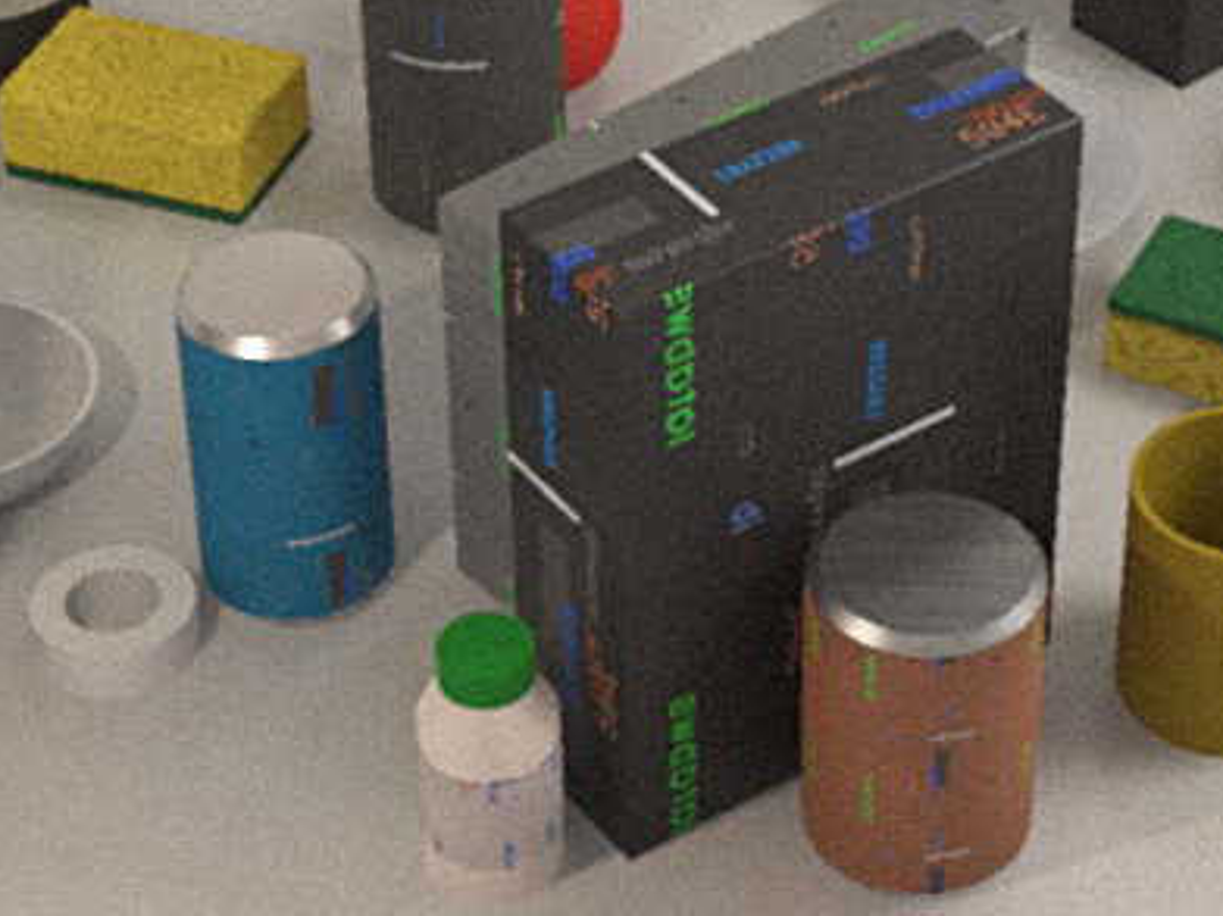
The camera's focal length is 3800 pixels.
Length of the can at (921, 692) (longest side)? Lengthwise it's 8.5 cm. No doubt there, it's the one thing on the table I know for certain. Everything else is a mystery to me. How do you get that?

Actual size ≈ 8.5 cm (as stated)
There's nothing to calculate: the length is 8.5 cm.
